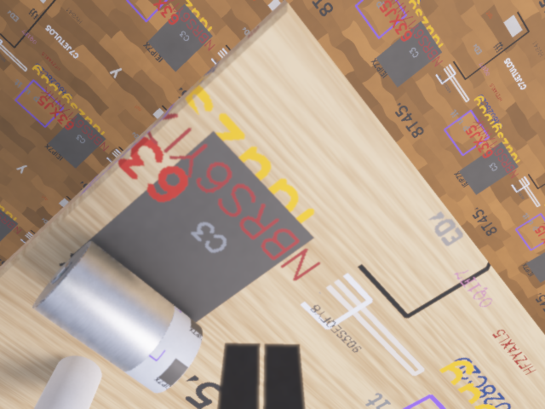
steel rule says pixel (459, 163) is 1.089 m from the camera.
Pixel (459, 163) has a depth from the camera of 1.089 m.
